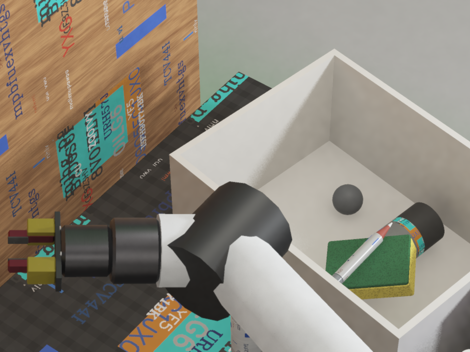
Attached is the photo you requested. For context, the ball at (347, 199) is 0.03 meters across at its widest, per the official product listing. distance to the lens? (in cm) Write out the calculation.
Real span = 3.0 cm (given)
Edge pixels: (332, 199), (363, 199)
Span in pixels = 363 - 332 = 31 px
Focal length: about 1400 px
Depth = focal length * real span / span in pixels = 1400 * 3.0 / 31 = 135.5 cm
